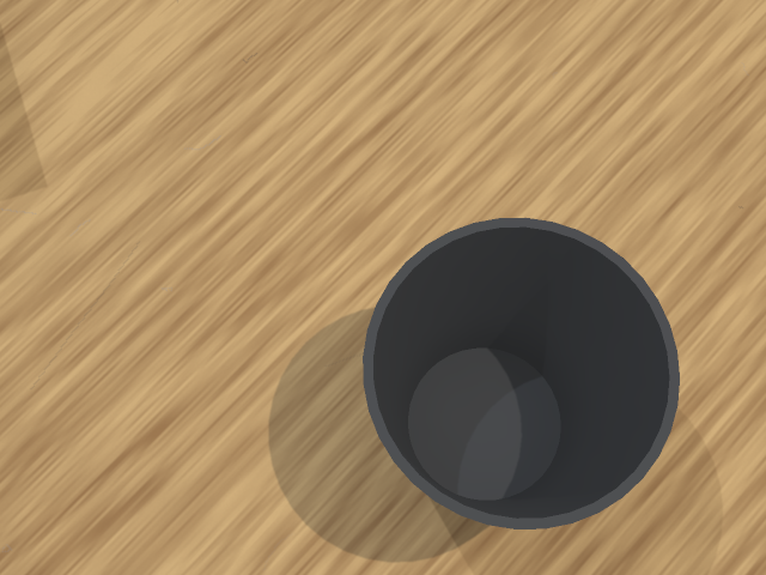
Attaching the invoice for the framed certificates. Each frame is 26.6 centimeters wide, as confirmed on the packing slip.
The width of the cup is 9 centimeters.
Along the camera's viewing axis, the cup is 41 centimeters out.
